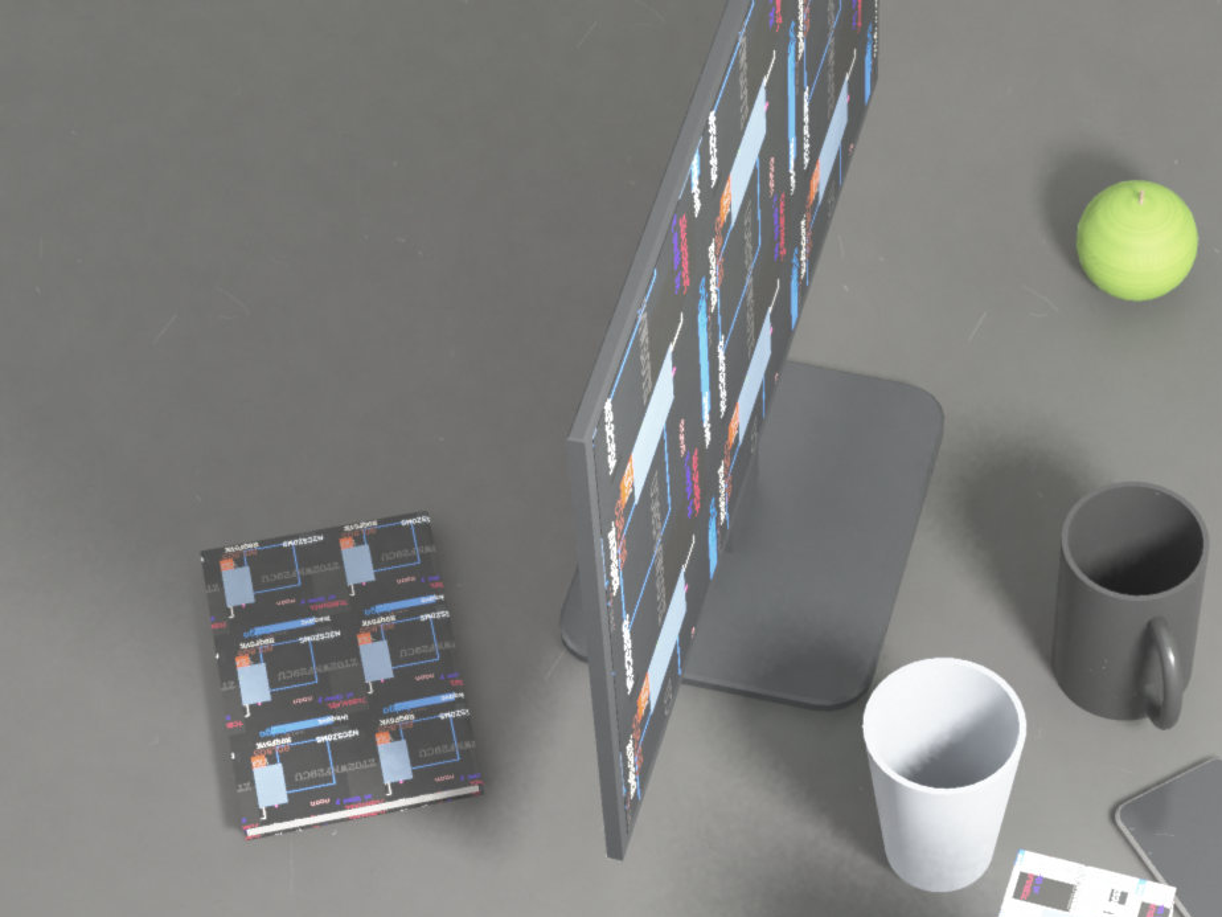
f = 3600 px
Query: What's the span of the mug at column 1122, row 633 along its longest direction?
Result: about 0.13 metres
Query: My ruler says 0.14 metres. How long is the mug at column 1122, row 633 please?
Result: 0.14 metres
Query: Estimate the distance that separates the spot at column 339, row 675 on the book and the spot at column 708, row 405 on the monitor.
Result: about 0.32 metres
